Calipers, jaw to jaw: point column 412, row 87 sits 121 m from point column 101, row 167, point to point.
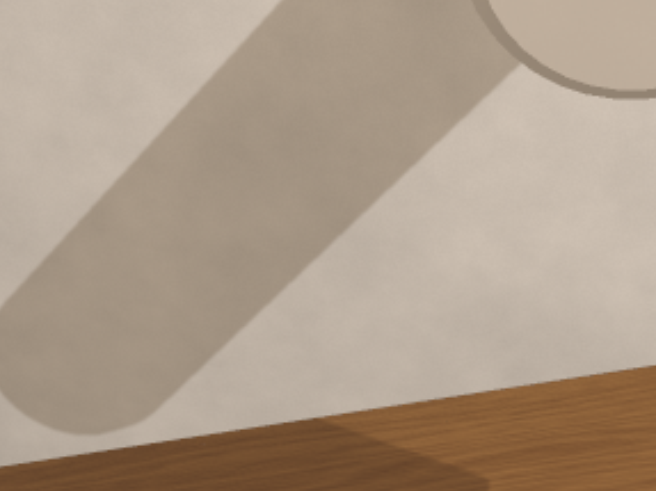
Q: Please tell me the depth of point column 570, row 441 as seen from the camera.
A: 815 millimetres.
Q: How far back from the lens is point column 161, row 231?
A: 402 millimetres.
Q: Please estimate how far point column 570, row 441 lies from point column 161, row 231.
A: 507 millimetres.
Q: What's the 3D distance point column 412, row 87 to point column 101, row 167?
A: It looks closer to 121 millimetres, so I'd double-check that 121 m.
